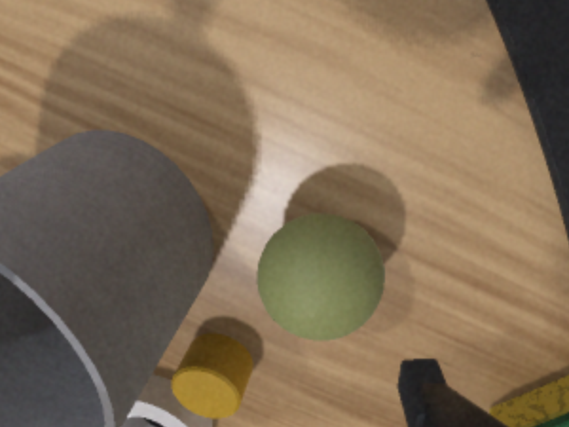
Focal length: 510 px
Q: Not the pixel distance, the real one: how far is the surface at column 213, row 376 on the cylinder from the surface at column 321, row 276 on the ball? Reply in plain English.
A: ~7.7 centimetres
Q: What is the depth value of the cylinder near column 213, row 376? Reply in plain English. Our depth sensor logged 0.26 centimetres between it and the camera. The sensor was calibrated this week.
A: That 0.26 centimetres doesn't fit this picture. I'd estimate 19.6 centimetres.
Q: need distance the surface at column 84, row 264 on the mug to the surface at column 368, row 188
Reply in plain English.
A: Around 9.8 centimetres, point to point.
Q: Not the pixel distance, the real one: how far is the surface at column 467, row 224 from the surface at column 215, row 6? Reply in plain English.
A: Around 11.6 centimetres, point to point.
